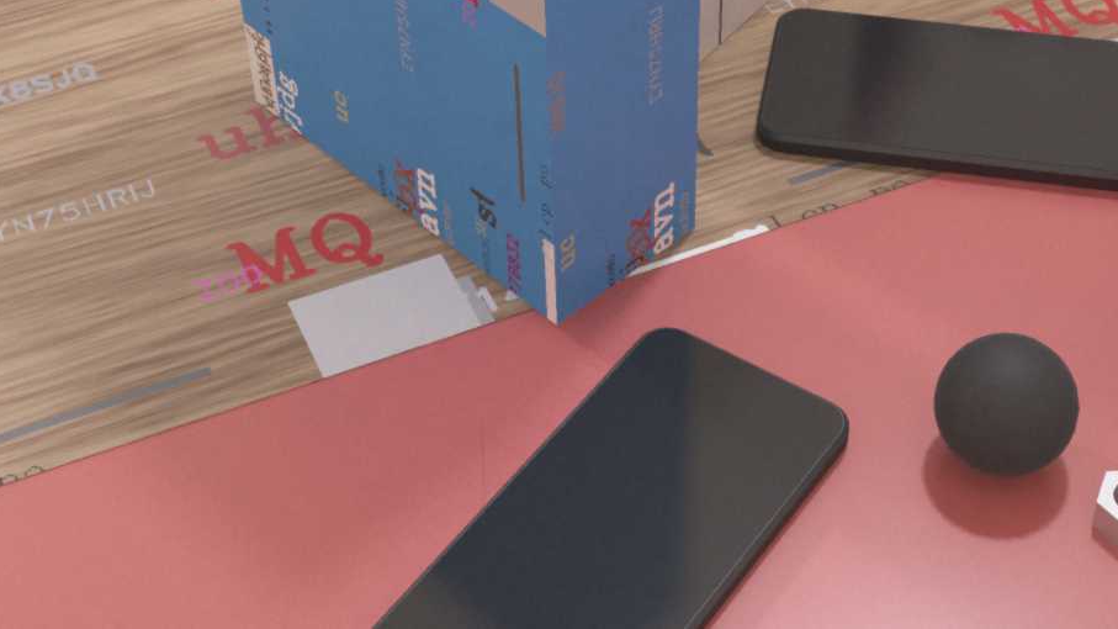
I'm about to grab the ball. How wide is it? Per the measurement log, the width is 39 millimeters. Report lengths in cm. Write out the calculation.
Physical size = 3.9 cm (as stated)
No estimate is needed, so the answer is 3.9 cm.
